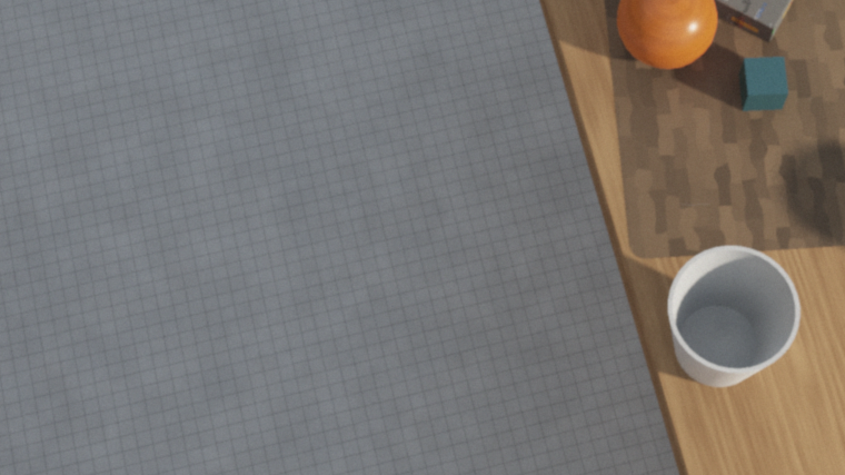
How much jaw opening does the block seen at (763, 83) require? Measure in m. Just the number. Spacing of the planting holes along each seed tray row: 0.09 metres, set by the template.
0.04
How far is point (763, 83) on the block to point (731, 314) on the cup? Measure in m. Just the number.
0.18
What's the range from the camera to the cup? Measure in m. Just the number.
1.3
